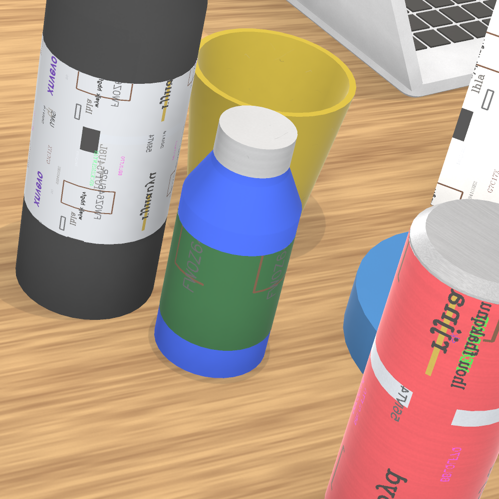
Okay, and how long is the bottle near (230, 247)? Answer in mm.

113 mm.

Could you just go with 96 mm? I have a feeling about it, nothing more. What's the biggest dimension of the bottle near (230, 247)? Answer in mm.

113 mm end to end.

